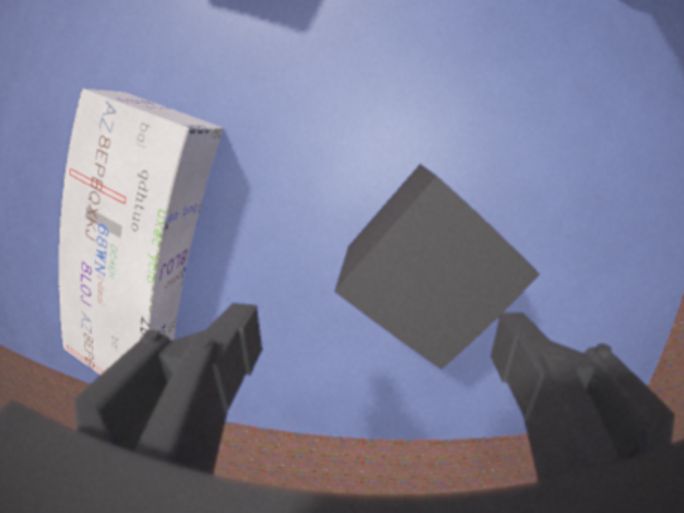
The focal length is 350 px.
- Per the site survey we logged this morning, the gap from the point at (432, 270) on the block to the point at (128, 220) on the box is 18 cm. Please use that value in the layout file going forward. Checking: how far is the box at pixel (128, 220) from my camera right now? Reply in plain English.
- 19.3 cm.
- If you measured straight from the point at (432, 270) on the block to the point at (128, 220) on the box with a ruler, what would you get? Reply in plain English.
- It's 18 cm, as stated.
